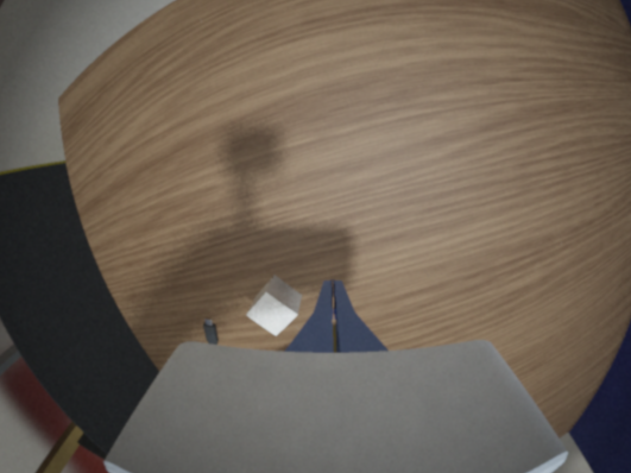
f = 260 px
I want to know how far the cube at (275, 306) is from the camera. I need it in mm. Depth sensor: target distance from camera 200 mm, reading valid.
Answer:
200 mm
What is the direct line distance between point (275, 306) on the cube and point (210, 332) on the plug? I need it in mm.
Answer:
102 mm
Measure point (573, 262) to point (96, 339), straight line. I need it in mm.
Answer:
866 mm
